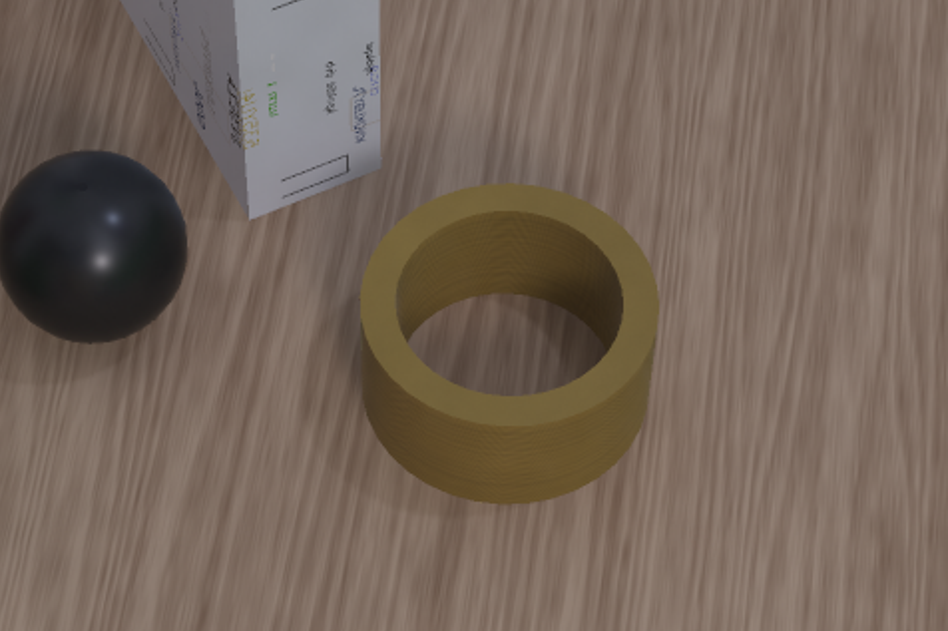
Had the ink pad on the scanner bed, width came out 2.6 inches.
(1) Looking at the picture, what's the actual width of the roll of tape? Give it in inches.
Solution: 4 inches
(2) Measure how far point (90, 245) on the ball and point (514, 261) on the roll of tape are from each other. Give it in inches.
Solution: 6 inches
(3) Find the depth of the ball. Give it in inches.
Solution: 39 inches
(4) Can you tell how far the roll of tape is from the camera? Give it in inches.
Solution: 41 inches
